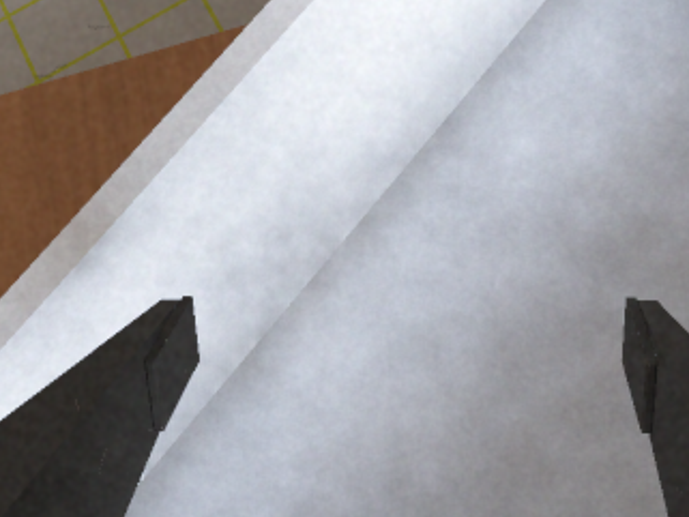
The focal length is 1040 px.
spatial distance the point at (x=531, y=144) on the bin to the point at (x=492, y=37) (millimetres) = 28
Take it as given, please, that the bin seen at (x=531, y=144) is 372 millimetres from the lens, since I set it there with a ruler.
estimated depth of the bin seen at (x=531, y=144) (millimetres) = 372
